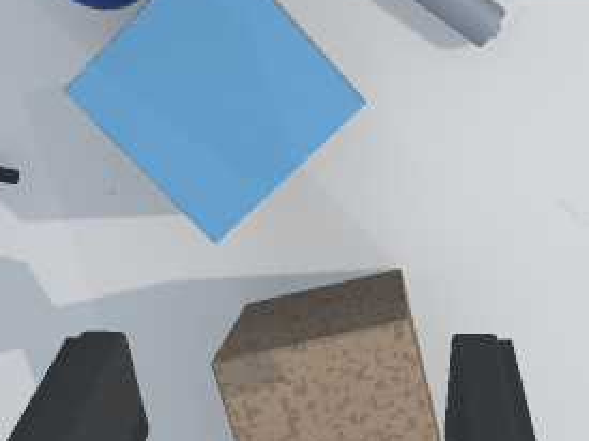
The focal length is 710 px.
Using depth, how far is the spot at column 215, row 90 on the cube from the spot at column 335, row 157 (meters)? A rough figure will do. 0.05m
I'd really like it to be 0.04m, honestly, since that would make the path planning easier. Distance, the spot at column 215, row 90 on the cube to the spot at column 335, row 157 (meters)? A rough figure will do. 0.05m
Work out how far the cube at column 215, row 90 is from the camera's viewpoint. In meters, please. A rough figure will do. 0.15m
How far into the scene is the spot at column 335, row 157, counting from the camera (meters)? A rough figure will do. 0.19m
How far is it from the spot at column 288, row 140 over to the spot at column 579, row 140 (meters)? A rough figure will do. 0.08m
